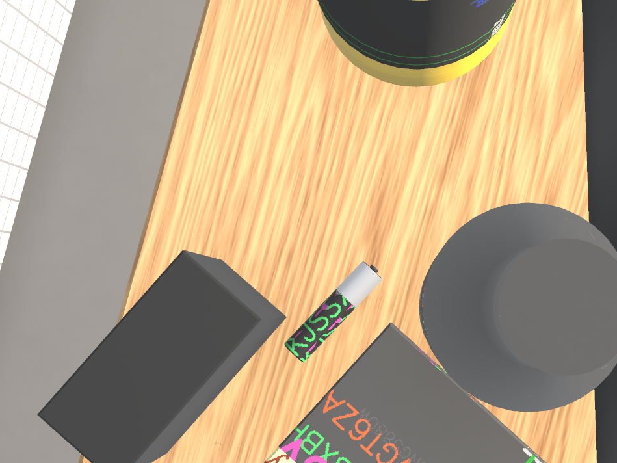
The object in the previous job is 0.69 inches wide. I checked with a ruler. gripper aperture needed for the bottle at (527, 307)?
2.3 inches
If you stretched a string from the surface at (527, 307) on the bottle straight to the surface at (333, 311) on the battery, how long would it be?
8.9 inches
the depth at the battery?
20.5 inches
